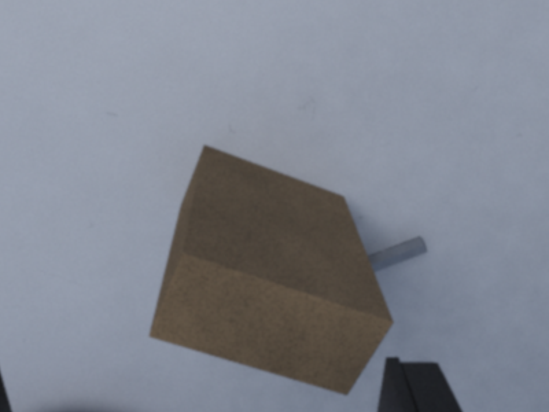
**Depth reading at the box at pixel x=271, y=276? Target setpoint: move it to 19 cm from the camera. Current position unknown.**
Around 16 cm.

